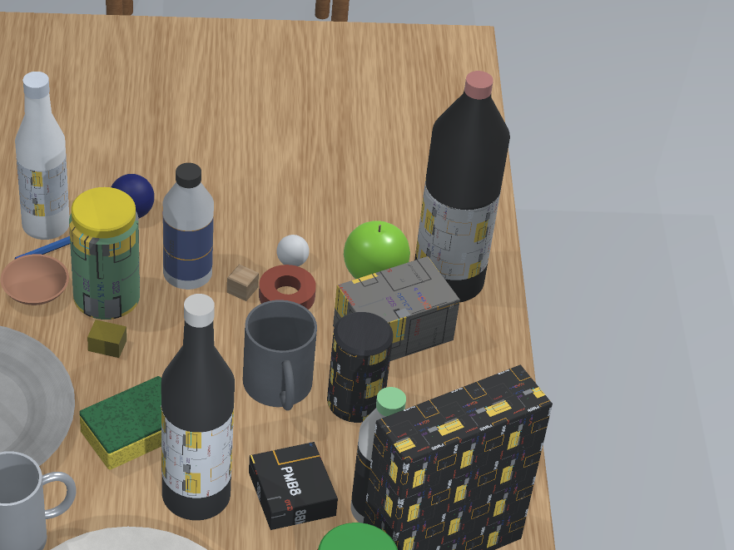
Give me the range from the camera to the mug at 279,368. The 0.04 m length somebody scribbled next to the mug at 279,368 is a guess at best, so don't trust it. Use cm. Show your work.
Actual size ≈ 12.1 cm
Endpoints: (274, 406), (283, 300)
Size in pixels = sqrt((283 - 274)^2 + (406 - 300)^2) = 106 px
Focal length ≈ 1870 px
Depth = focal length * actual size / size in pixels = 1870 * 12.1 / 106 = 213.5 cm
